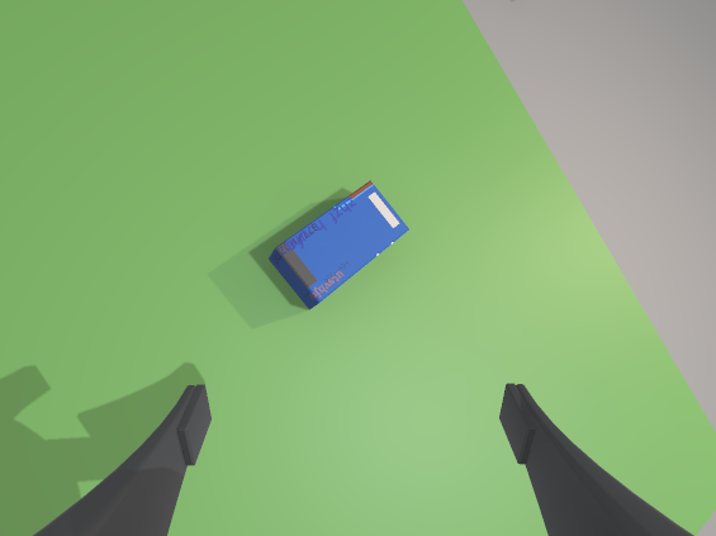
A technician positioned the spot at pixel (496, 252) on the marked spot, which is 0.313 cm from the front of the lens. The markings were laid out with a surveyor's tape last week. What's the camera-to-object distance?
Roughly 0.313 meters. The 0.313 cm figure must have the wrong number or unit.

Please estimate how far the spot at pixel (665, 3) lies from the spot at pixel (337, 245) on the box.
Somewhere around 2.405 meters.

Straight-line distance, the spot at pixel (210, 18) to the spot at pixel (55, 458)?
Close to 0.26 meters.

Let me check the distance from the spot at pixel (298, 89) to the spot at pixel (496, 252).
Straight line: 0.172 meters.

